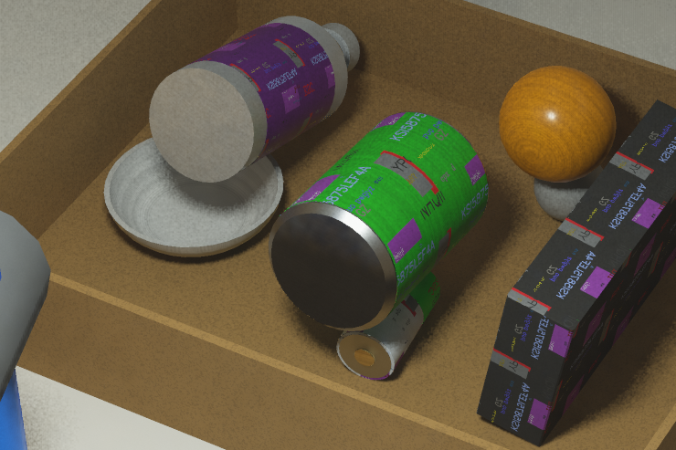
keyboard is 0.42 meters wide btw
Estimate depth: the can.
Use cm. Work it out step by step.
Physical size ≈ 7.3 cm
Opposite edges: (328, 169), (429, 271)
Size in pixels = √((429 - 328)² + (271 - 169)²) = 144 px
Focal length ≈ 2990 px
Depth = focal length · physical size / size in pixels = 2990 · 7.3 / 144 = 151.6 cm
